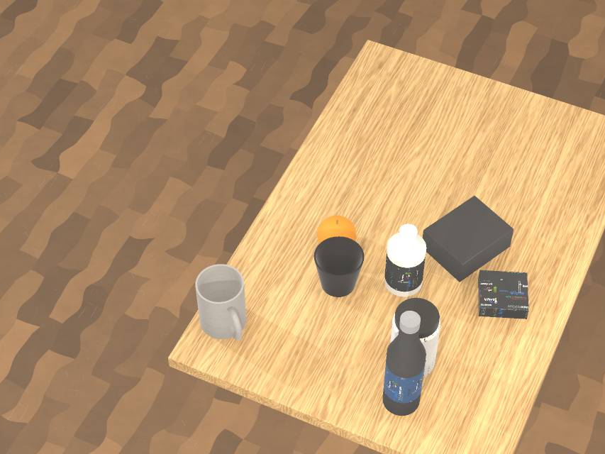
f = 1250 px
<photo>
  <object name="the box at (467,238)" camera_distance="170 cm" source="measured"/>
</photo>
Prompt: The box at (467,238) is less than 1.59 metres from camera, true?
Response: No.

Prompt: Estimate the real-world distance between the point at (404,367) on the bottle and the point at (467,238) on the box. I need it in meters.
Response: 0.28 metres.

